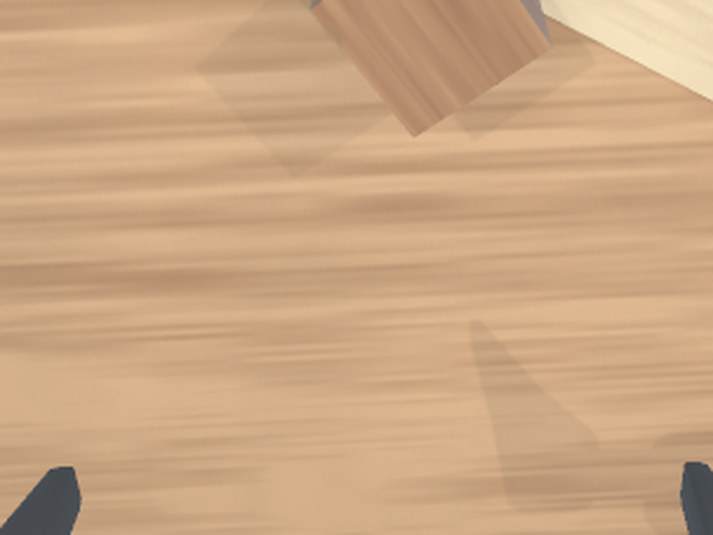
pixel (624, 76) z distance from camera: 11.3 inches
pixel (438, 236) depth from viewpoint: 12.5 inches
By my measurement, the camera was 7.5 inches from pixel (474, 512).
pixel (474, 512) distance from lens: 7.5 inches
